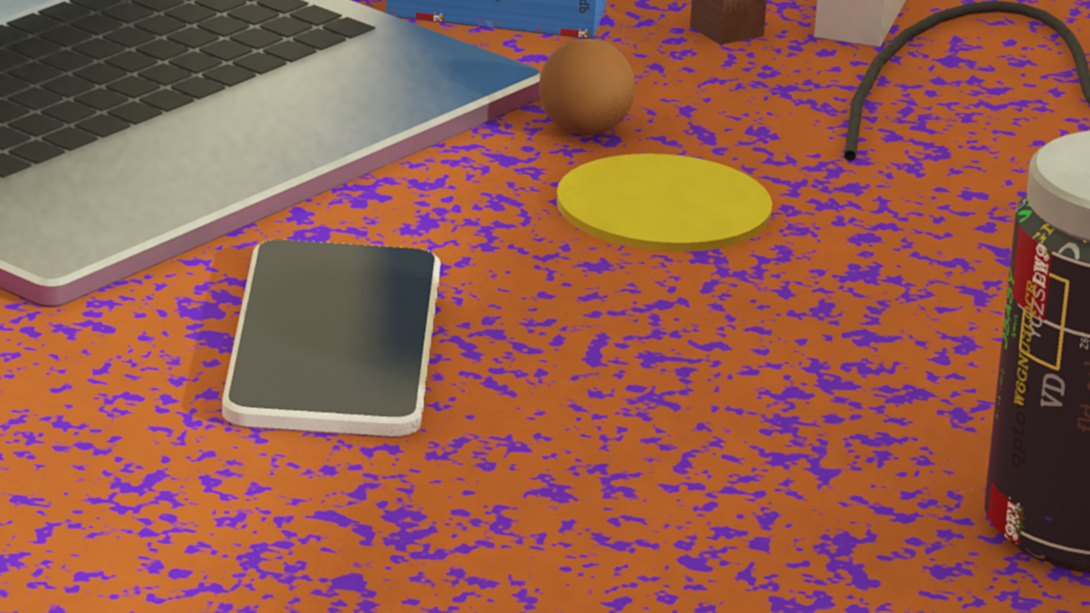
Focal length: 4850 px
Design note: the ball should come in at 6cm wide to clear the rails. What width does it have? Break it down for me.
Distance: about 199.2 cm
Edge pixels: (539, 87), (634, 87)
Span in pixels = 634 - 539 = 95 px
Real span = distance * span in pixels / focal length = 199.2 * 95 / 4850 = 3.9 cm
